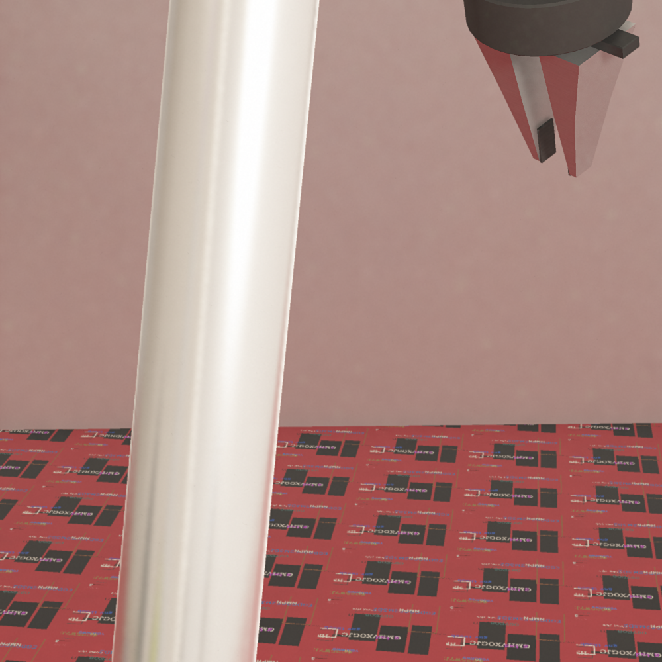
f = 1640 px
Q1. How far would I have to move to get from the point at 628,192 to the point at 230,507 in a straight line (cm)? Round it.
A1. 315

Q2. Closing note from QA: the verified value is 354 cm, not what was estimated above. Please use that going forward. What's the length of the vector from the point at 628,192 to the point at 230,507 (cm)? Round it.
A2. 354

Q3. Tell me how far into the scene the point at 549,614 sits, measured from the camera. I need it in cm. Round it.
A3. 313

